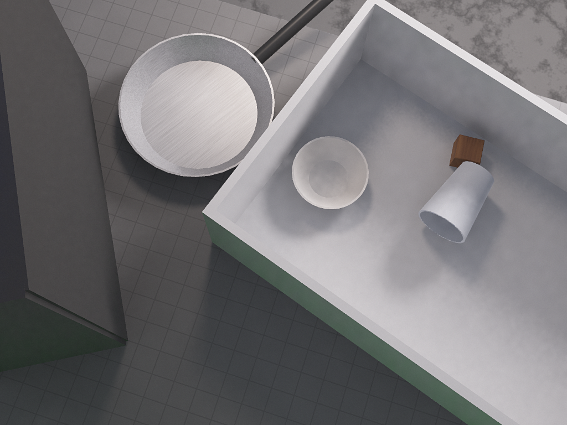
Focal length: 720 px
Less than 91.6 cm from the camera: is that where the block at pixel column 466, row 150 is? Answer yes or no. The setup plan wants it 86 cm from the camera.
No

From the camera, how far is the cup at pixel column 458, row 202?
104.6 cm

